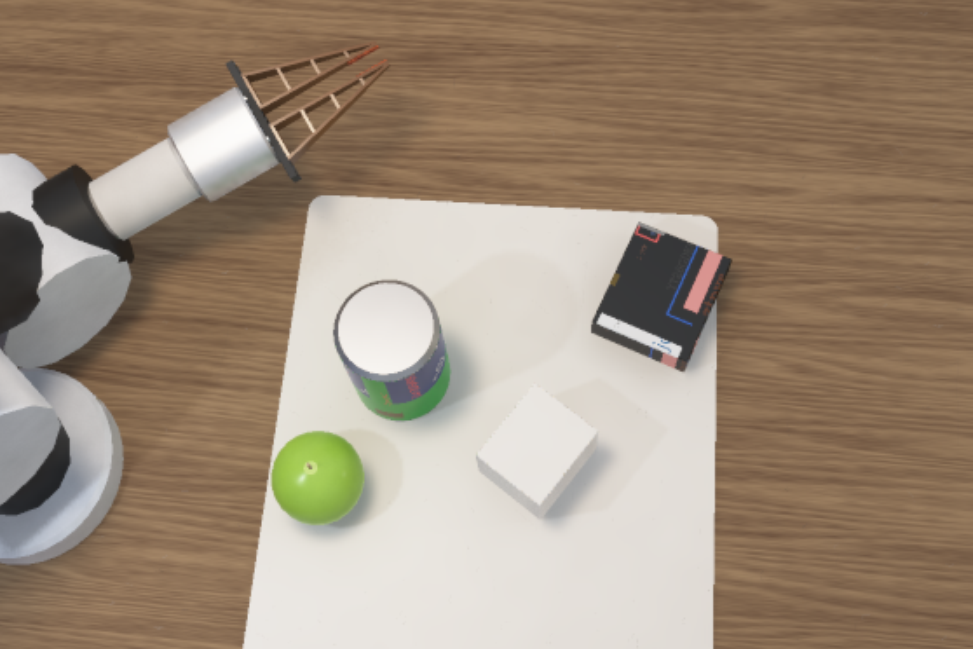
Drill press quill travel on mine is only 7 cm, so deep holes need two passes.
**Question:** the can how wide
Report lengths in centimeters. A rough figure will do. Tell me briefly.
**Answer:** 7 cm, roughly.

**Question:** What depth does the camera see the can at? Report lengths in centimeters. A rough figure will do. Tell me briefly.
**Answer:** That's 88 cm.

